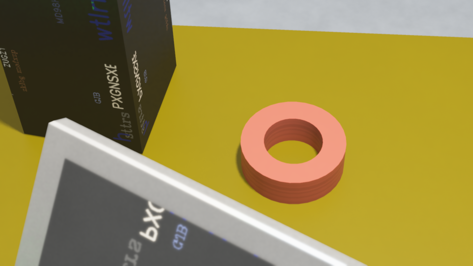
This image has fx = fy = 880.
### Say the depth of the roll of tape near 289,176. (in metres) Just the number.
0.46

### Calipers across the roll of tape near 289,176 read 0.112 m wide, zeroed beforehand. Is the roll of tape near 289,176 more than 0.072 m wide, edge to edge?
yes

